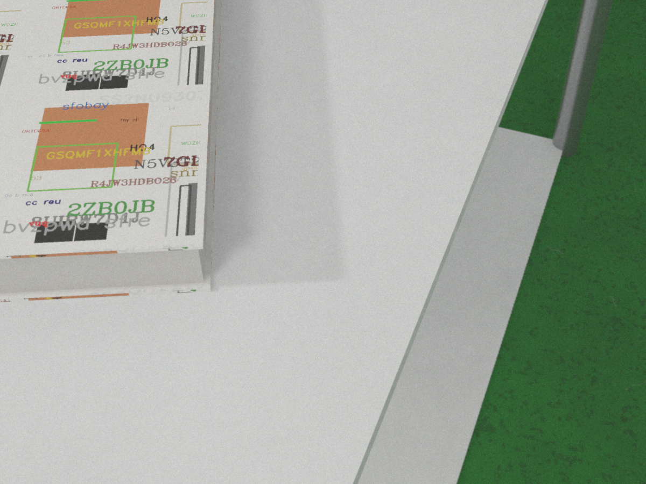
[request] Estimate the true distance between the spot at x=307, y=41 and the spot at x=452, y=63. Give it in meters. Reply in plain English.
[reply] Measured point to point, the spot at x=307, y=41 and the spot at x=452, y=63 are 0.045 meters apart.
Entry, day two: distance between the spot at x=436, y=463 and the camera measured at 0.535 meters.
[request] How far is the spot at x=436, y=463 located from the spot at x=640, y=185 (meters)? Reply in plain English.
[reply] Taking depth into account, the spot at x=436, y=463 and the spot at x=640, y=185 are 0.277 meters apart.
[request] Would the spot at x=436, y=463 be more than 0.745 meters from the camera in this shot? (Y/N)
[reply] N.
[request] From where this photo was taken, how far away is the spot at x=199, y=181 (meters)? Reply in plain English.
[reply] The z-distance from the camera to the spot at x=199, y=181 is 0.23 meters.
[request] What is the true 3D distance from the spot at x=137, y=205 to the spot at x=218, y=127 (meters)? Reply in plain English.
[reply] Measured point to point, the spot at x=137, y=205 and the spot at x=218, y=127 are 0.051 meters apart.
